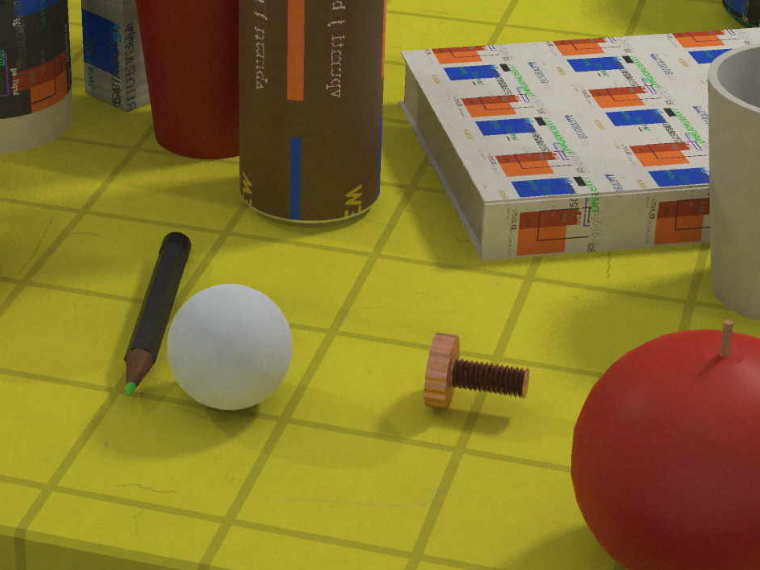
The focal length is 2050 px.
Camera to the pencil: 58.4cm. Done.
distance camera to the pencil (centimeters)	58.4
